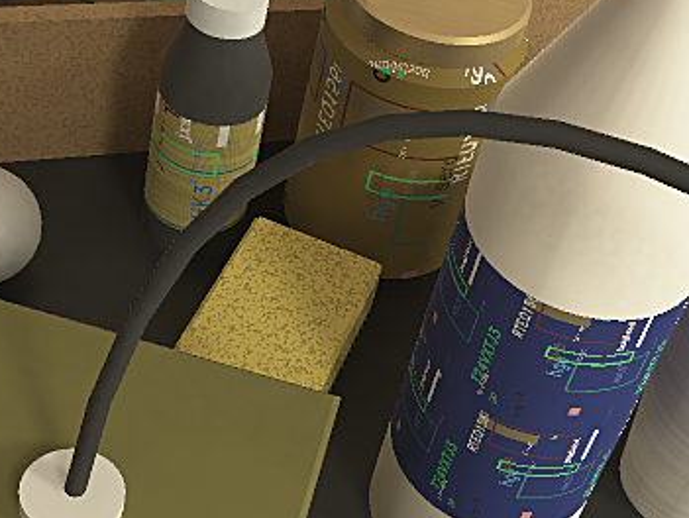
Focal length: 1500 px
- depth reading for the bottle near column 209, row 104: 567 mm.
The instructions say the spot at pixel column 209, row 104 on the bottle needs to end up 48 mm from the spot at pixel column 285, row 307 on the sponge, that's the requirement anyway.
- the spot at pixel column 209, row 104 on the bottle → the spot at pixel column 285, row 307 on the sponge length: 82 mm.
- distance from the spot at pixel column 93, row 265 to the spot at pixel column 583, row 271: 258 mm.
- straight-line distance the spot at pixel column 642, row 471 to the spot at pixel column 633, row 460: 8 mm.
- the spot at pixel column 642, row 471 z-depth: 564 mm.
